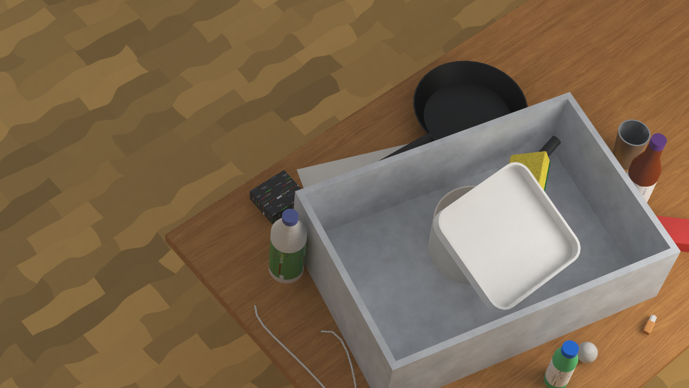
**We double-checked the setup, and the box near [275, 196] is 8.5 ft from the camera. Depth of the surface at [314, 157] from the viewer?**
That's 8.8 ft.

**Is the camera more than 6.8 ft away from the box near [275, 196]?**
yes

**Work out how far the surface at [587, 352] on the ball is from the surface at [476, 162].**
1.4 ft

